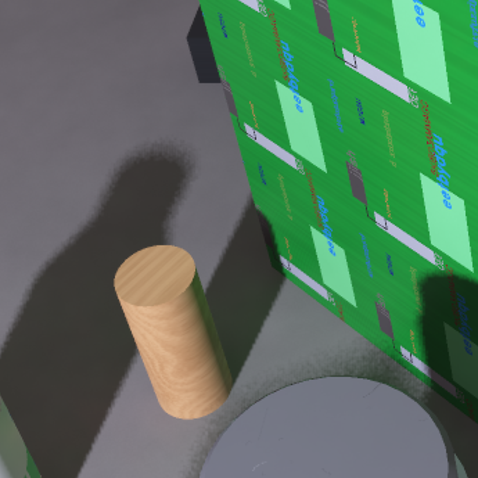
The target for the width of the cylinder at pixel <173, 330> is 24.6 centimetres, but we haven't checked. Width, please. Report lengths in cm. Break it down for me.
Depth ≈ 54.2 cm
Endpoints: (136, 344), (213, 319)
Apparent span = √((213 − 136)² + (344 − 319)²) = 81 px
Focal length ≈ 1450 px
Actual span = depth × apparent span / focal length = 54.2 × 81 / 1450 = 3.0 cm
